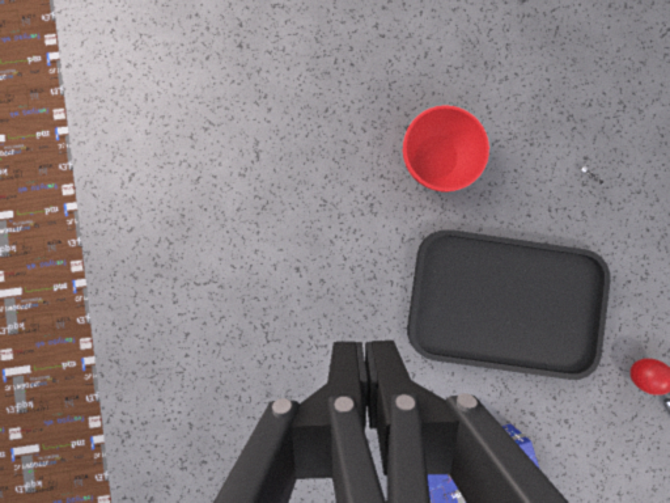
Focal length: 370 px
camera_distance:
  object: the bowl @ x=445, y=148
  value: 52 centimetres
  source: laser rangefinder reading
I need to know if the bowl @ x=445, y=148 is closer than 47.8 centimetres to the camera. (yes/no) no
